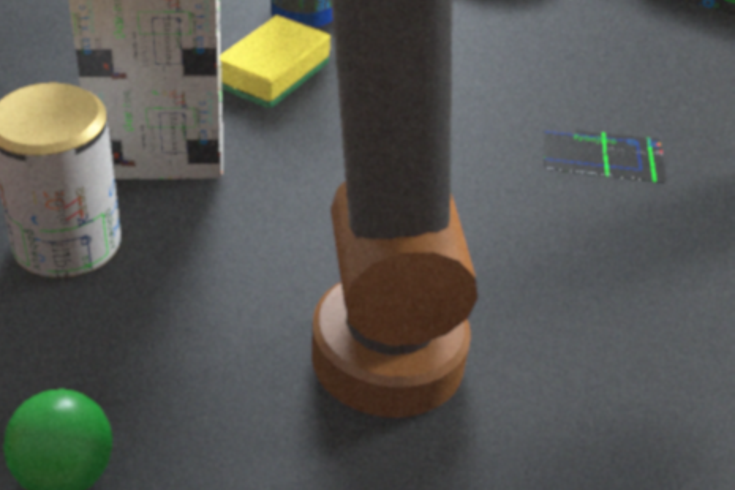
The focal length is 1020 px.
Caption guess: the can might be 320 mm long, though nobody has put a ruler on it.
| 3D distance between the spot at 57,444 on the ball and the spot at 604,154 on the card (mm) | 478 |
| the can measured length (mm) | 125 |
